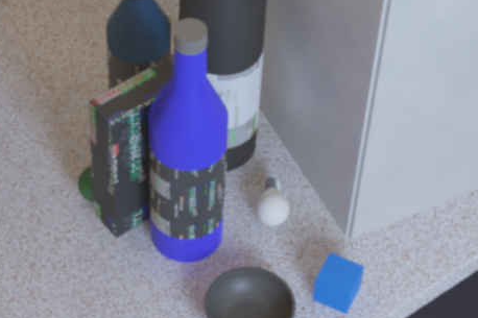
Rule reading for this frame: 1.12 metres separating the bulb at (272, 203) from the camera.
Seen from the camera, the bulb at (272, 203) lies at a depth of 1.12 metres.
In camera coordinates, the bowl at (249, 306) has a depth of 1.08 metres.
